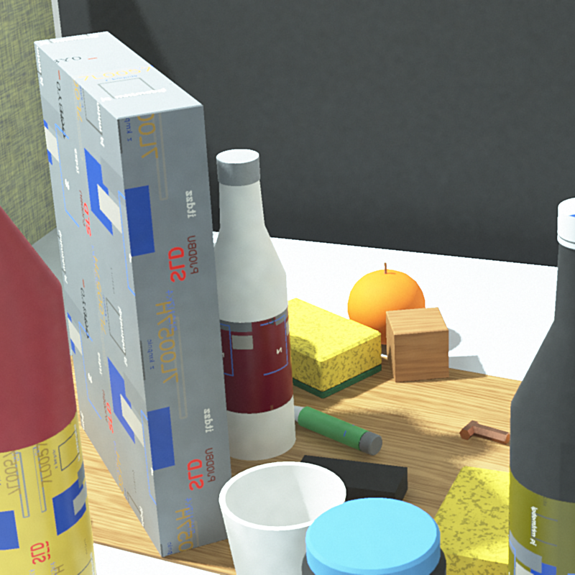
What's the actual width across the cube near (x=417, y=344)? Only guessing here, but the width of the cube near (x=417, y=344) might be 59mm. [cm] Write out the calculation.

Distance ≈ 121.8 cm
Opposite edges: (386, 347), (447, 342)
Span in pixels = √((447 - 386)² + (347 - 342)²) = 61 px
Focal length ≈ 1490 px
Actual span = distance × span in pixels / focal length = 121.8 × 61 / 1490 = 5.0 cm
